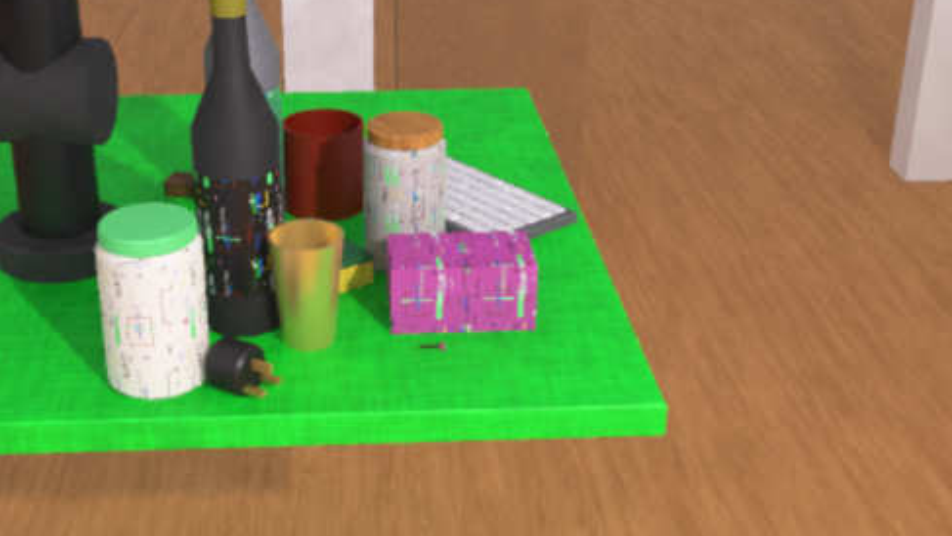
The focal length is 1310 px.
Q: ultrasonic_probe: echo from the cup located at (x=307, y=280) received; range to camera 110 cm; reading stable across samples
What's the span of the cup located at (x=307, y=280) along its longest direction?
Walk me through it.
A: Depth ≈ 110.0 cm (from the question)
Opposite edges: (305, 220), (305, 351)
Size in pixels = 351 − 220 = 131 px
True size = depth × size in pixels ÷ focal length = 110.0 × 131 ÷ 1310 = 11.0 cm
